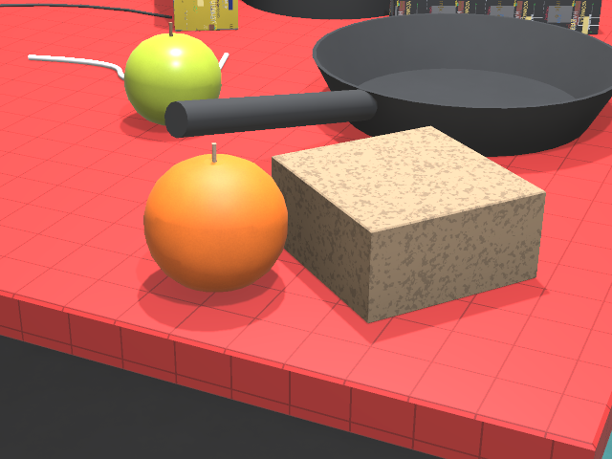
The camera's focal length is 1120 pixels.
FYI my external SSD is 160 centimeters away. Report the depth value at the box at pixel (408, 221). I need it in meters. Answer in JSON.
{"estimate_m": 0.574}
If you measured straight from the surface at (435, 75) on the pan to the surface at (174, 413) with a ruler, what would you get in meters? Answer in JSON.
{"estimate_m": 0.962}
